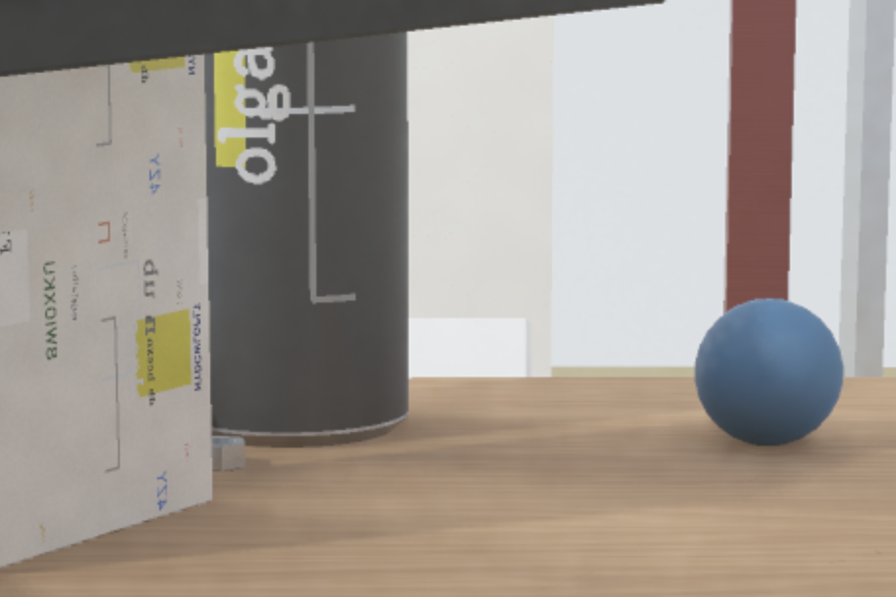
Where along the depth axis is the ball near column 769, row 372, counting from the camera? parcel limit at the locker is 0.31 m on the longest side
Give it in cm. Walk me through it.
True size ≈ 3.8 cm
Opposite edges: (696, 372), (841, 372)
Apparent size = 841 − 696 = 145 px
Focal length ≈ 2750 px
Distance from the camera = focal length × true size / apparent size = 2750 × 3.8 / 145 = 72.1 cm
